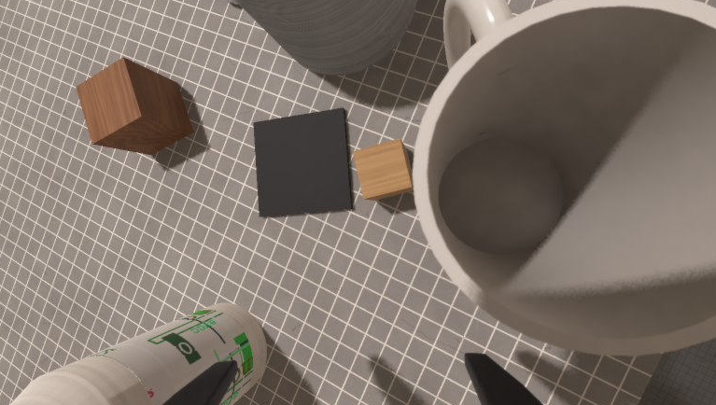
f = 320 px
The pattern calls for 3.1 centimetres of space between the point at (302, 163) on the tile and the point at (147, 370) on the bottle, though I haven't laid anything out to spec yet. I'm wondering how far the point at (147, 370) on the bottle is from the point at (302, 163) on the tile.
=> approx. 12.3 centimetres
